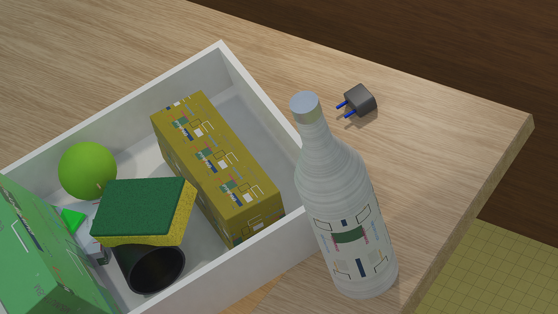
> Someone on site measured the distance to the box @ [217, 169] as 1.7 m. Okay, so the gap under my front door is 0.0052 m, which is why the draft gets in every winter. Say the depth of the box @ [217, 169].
1.7 m
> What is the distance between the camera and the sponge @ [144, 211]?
1.66 m
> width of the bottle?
0.07 m
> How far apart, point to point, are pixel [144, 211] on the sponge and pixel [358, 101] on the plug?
0.27 m
